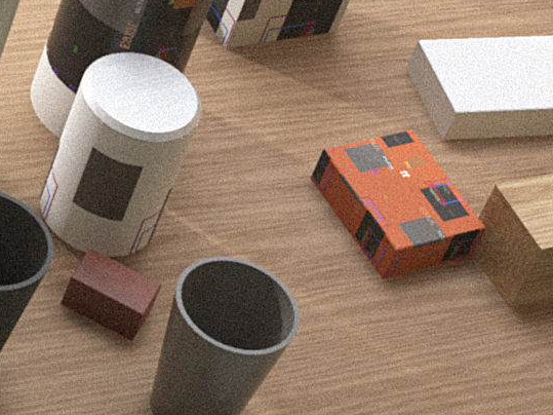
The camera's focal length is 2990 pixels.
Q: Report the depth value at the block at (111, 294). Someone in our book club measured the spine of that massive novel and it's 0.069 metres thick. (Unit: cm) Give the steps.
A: Actual span ~ 5.1 cm
Opposite edges: (73, 274), (148, 314)
Span in the image = sqrt((148 - 73)**2 + (314 - 274)**2) = 85 px
Distance = focal length * actual span / span in the image = 2990 * 5.1 / 85 = 179.4 cm
